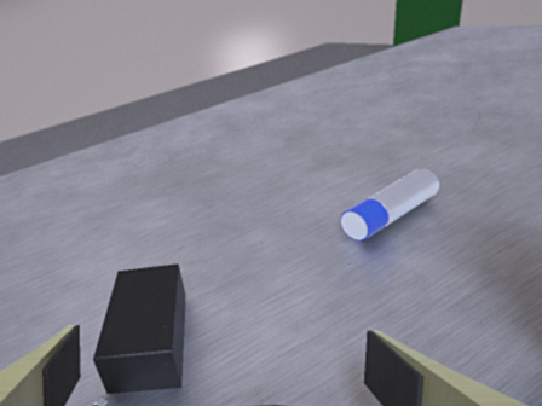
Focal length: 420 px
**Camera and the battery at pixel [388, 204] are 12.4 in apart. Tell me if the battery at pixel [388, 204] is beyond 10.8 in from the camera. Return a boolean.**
true

